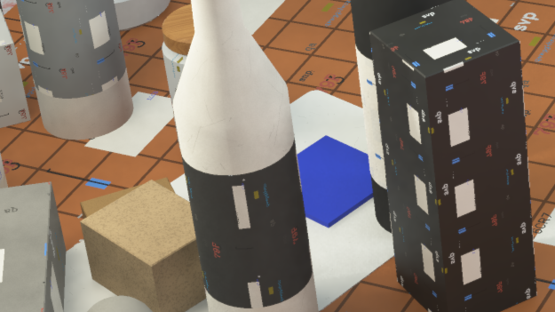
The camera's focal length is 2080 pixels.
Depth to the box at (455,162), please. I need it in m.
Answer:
1.36
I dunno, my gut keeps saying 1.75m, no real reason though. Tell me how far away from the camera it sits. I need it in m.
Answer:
1.36
